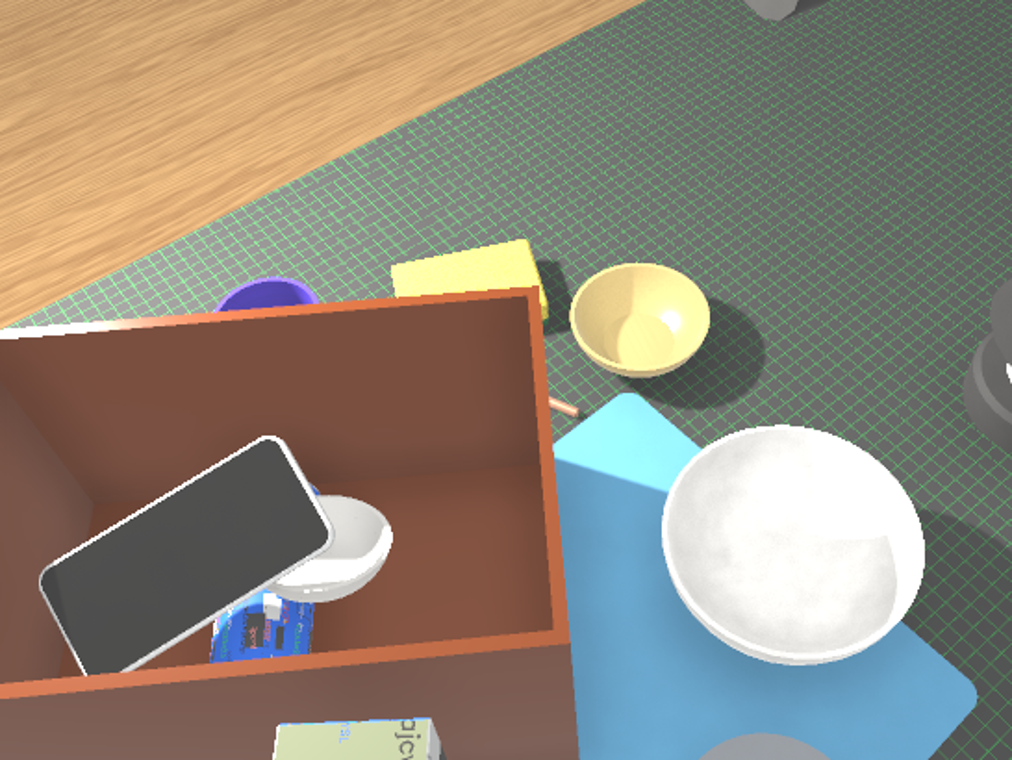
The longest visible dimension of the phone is 14.2 centimeters.
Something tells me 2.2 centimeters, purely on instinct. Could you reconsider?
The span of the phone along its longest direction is 14.2 centimeters.
